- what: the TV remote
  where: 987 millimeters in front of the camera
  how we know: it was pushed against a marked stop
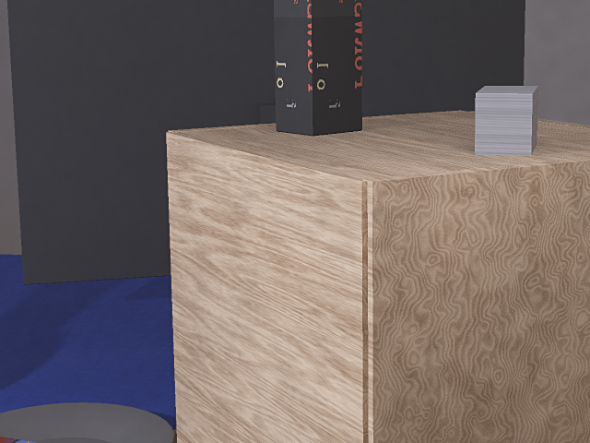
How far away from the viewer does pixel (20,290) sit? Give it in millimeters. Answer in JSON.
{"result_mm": 1678}
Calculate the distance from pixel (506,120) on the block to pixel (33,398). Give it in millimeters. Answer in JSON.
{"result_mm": 677}
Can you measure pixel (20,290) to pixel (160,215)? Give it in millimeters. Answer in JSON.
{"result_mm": 418}
